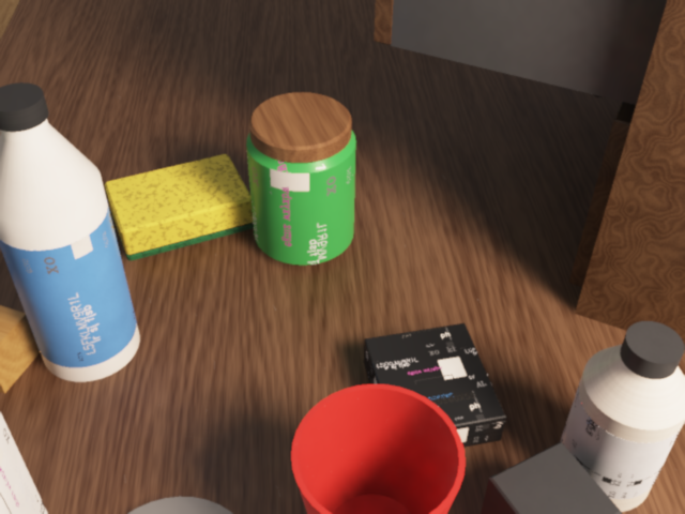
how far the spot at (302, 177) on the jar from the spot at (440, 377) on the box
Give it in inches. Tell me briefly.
6.8 in or so.
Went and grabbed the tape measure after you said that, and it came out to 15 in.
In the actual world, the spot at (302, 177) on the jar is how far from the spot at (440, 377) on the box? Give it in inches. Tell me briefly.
Straight line: 15 in.
